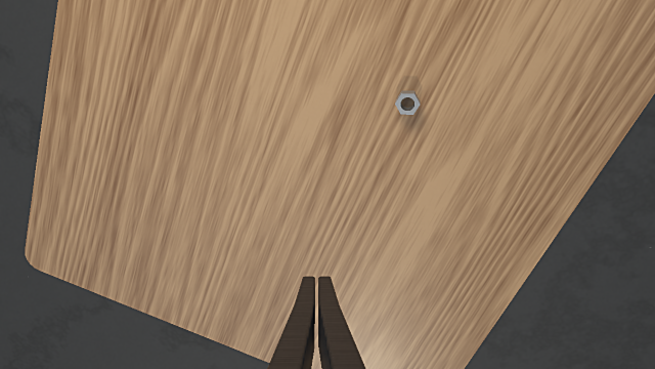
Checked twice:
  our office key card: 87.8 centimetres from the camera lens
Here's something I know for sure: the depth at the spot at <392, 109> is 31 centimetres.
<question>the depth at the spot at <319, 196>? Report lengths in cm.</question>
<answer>About 34.1 centimetres</answer>
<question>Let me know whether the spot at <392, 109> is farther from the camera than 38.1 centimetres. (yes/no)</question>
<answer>No</answer>
